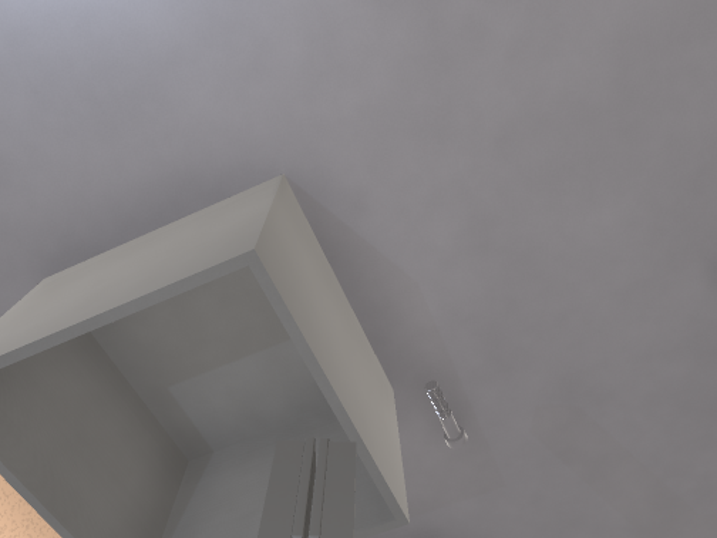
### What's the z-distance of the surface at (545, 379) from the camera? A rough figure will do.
31 cm

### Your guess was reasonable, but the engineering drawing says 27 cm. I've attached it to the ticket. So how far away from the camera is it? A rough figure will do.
27 cm

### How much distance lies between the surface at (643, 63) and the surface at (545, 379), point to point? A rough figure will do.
15 cm

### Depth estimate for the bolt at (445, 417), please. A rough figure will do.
27 cm

